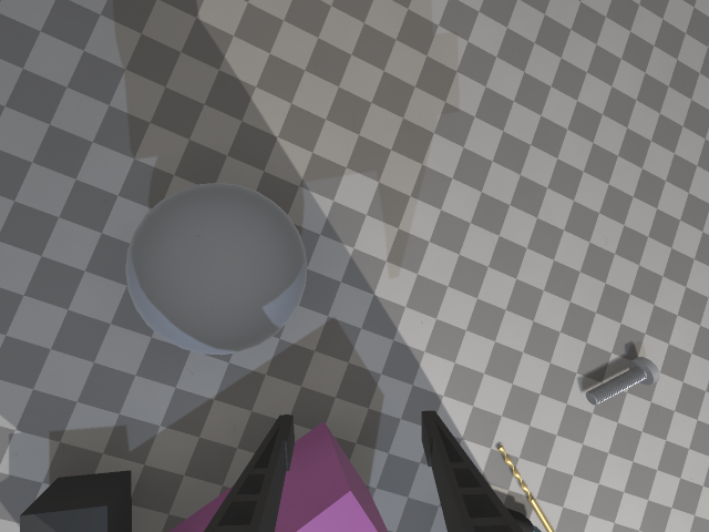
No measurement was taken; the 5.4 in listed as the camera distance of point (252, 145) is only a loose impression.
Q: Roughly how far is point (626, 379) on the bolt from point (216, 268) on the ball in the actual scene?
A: Roughly 8.9 in
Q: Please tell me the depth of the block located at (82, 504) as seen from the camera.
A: Roughly 6.3 in
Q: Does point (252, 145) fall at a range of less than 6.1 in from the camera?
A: No
